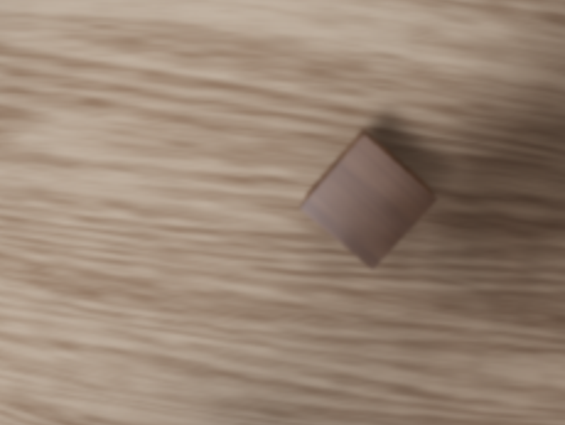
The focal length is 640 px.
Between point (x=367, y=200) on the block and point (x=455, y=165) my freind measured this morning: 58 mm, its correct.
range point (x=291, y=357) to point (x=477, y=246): 108 mm
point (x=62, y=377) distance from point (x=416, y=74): 244 mm
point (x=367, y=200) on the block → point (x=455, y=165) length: 58 mm
